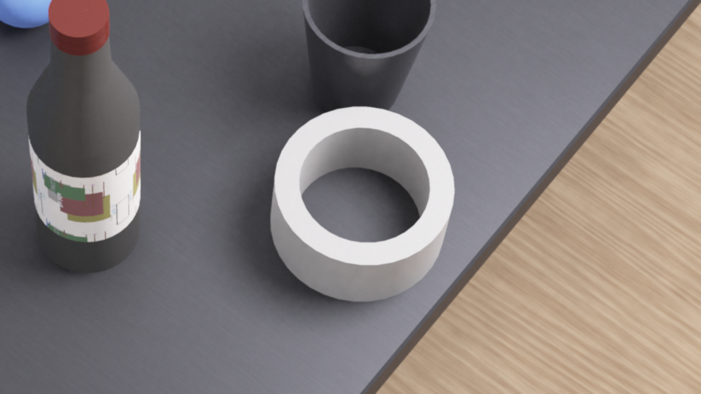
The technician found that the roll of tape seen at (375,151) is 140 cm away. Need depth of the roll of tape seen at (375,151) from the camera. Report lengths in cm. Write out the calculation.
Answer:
Distance from the camera ≈ 140.0 cm (as stated)
There's nothing to calculate: the depth is 140.0 cm.
